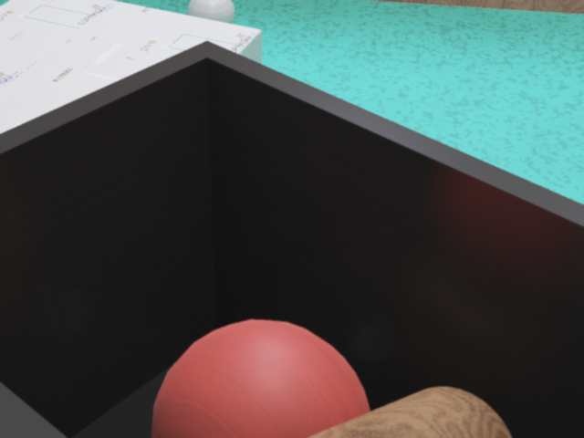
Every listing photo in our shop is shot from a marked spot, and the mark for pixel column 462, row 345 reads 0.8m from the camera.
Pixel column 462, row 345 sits 0.8m from the camera.
